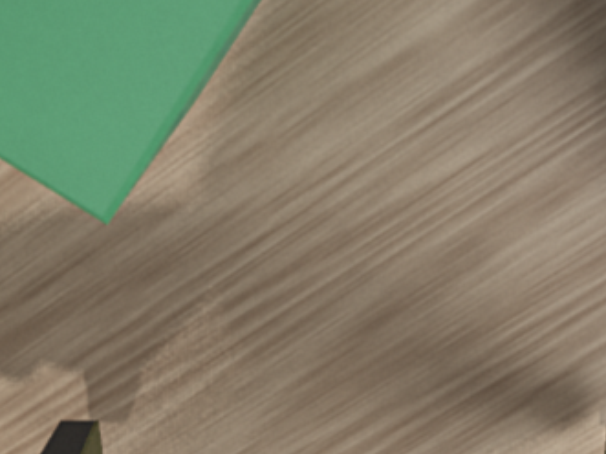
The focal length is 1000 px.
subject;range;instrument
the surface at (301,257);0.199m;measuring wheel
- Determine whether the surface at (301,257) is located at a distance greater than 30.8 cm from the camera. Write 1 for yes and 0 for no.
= 0
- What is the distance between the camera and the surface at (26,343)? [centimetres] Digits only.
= 21
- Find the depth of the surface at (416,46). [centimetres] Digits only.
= 18.3
